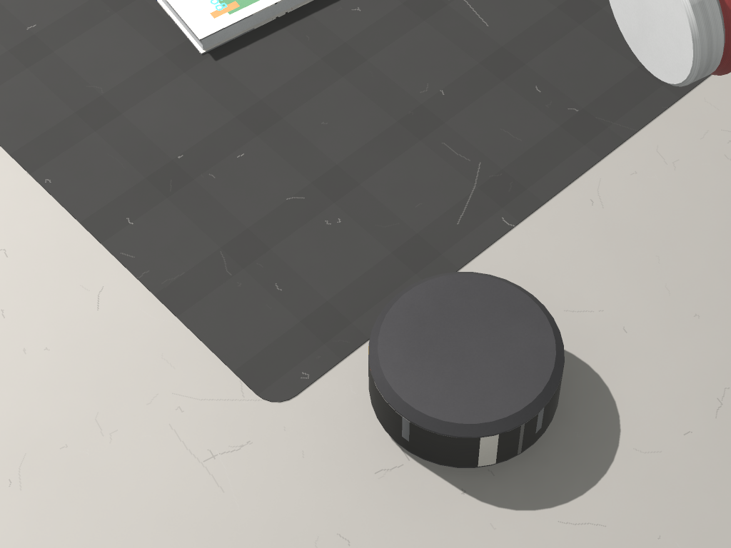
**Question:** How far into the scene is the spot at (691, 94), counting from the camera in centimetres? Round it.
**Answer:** 87

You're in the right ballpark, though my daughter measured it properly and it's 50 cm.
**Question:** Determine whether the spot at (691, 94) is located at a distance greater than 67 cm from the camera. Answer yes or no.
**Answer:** no

